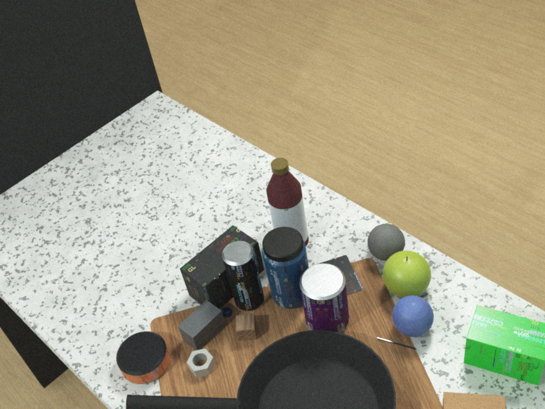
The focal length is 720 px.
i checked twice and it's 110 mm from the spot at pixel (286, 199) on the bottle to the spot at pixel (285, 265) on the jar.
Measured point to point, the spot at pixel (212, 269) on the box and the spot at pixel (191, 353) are 120 mm apart.
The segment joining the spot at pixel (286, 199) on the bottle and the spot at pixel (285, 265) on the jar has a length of 110 mm.
